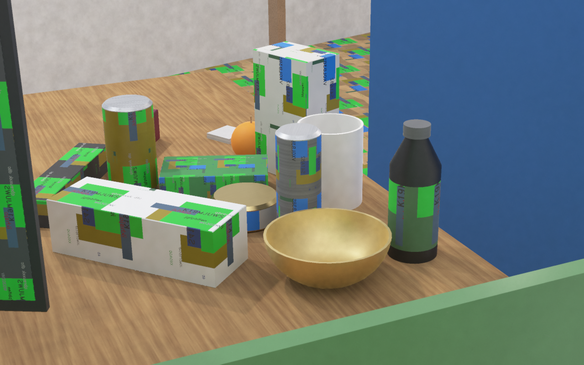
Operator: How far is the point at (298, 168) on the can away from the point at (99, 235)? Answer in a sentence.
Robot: That's roughly 23.5 centimeters.
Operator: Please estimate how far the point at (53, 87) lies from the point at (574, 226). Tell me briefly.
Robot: About 333.1 centimeters.
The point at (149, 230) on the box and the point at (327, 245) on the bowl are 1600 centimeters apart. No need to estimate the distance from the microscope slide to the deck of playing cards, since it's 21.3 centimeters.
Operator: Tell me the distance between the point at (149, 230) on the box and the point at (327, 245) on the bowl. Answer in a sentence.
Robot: That 1600 centimeters doesn't fit this picture. I'd estimate 20.2 centimeters.
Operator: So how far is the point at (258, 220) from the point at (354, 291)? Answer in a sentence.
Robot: That's roughly 18.1 centimeters.
